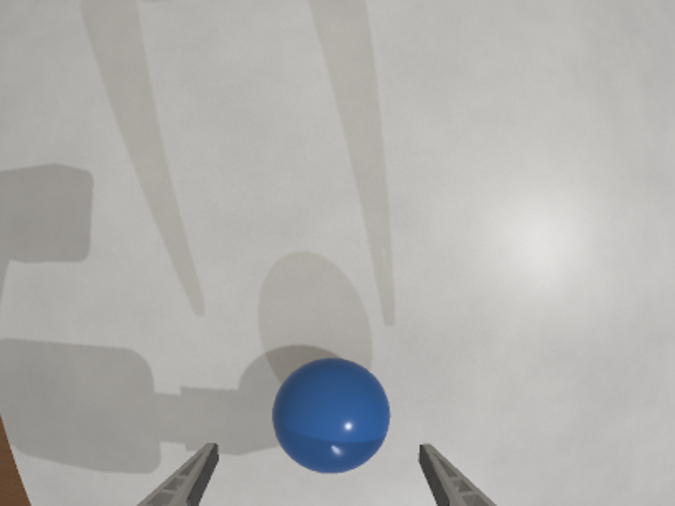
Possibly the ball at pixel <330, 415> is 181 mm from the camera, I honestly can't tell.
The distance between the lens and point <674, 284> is 168 mm.
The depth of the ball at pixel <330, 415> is 128 mm.
